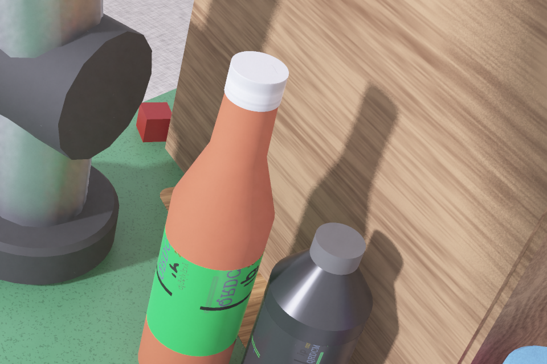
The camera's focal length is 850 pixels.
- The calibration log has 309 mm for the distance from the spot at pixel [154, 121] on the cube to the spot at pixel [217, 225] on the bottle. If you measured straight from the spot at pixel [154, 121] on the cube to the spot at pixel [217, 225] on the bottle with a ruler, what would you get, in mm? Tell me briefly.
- According to the information above, 309 mm.
